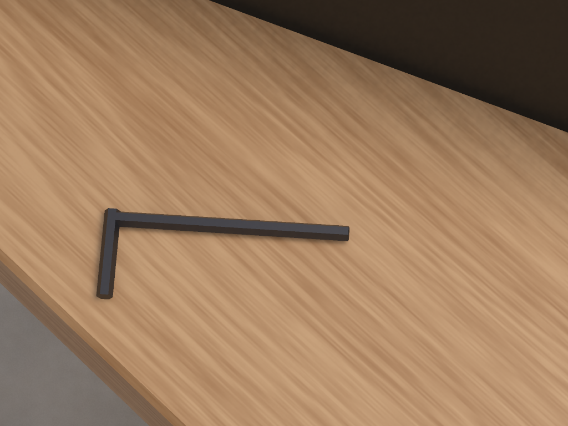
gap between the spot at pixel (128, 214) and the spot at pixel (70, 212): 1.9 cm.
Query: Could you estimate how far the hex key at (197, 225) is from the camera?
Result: That's 64.8 cm.
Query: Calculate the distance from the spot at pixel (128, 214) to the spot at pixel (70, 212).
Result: It comes to 1.9 cm.
